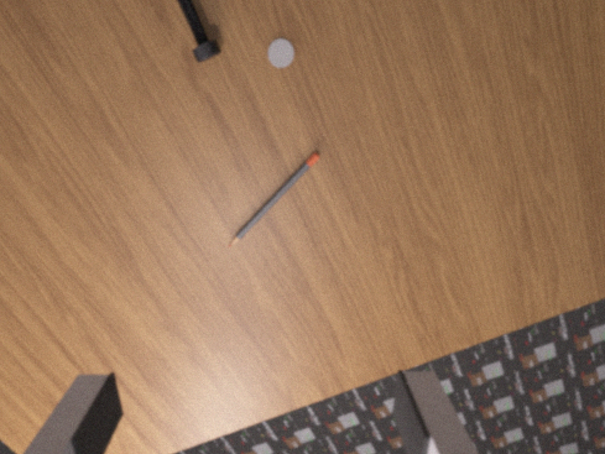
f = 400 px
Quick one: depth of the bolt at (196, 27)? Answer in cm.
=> 32 cm.
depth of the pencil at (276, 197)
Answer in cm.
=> 39 cm.
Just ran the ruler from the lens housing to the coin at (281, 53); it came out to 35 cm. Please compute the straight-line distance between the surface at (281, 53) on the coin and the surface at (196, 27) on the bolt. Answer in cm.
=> 7 cm.
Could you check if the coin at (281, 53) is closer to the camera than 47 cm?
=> Yep.
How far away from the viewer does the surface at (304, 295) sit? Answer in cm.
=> 44 cm.
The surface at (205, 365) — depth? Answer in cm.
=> 47 cm.
